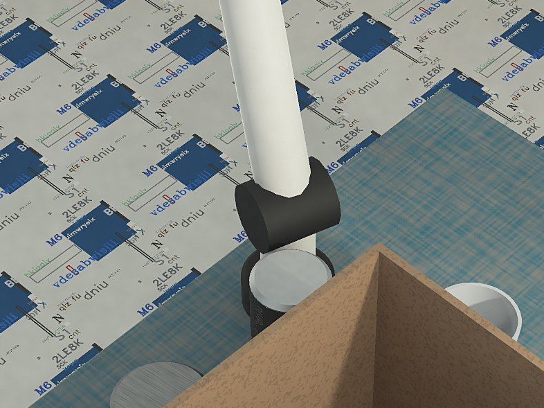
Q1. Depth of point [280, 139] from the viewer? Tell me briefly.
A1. 5.3 ft, roughly.

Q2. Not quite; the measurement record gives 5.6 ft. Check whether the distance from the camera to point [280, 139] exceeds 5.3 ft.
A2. Yes.

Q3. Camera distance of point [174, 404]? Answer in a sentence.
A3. The depth is 4.9 ft.

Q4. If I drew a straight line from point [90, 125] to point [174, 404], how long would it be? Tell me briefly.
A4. Straight line: 5 ft.

